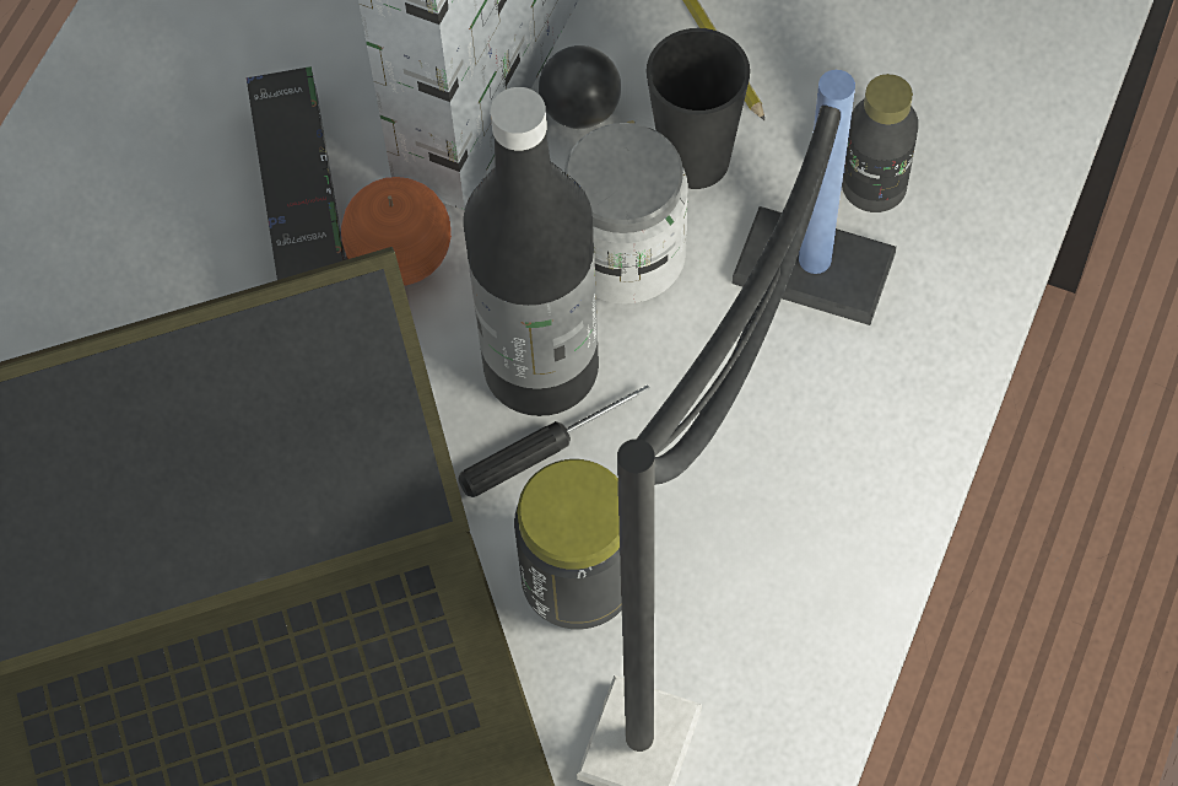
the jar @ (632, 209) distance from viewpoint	147 cm
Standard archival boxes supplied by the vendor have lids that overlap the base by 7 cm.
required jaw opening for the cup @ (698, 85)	6 cm
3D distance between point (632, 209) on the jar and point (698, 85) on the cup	14 cm
